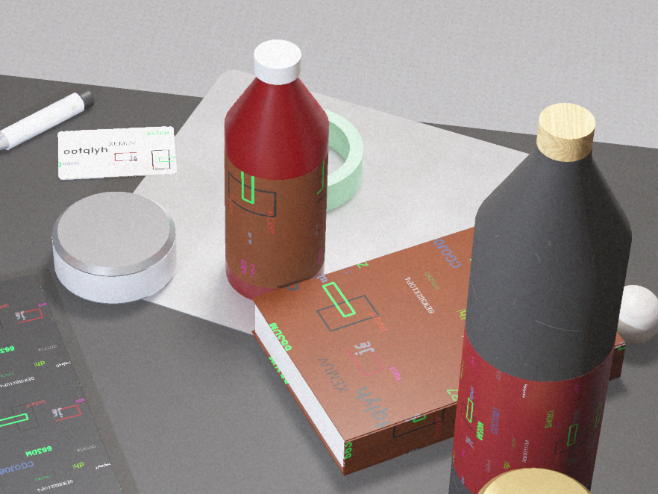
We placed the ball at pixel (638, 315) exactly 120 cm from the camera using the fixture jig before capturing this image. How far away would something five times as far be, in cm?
600 cm.
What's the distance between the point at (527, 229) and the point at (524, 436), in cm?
Approx. 12.4 cm.
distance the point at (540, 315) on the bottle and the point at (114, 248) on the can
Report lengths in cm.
Approx. 32.2 cm.
